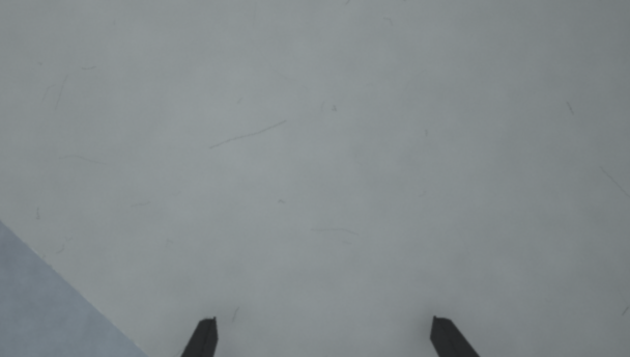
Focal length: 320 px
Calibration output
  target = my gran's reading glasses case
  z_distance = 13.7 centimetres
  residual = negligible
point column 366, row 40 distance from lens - 13.5 centimetres.
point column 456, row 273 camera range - 12.6 centimetres.
